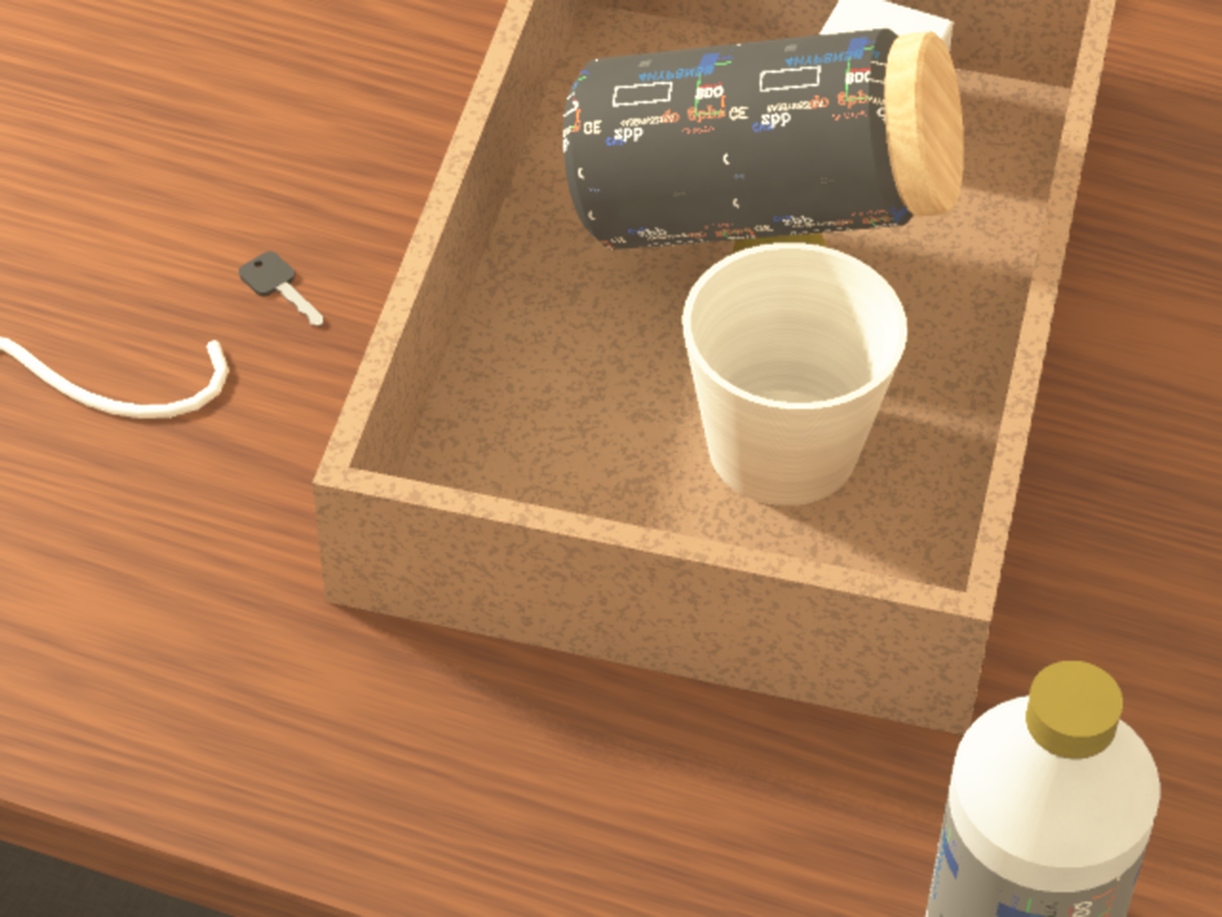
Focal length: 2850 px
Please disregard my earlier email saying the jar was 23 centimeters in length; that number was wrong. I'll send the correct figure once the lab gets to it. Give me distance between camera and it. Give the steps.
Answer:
Physical size: about 16.5 cm
Endpoints: (566, 161), (961, 119)
Apparent size = sqrt((961 - 566)^2 + (161 - 119)^2) = 397 px
Depth = focal length * physical size / apparent size = 2850 * 16.5 / 397 = 118.5 cm
